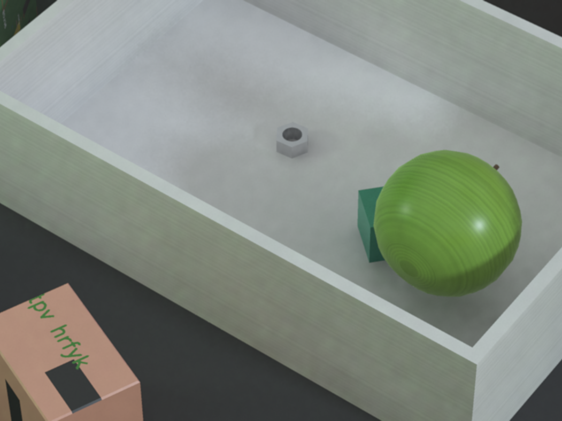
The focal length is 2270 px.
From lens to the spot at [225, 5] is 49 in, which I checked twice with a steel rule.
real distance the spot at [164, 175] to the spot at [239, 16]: 5 in
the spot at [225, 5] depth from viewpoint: 49 in
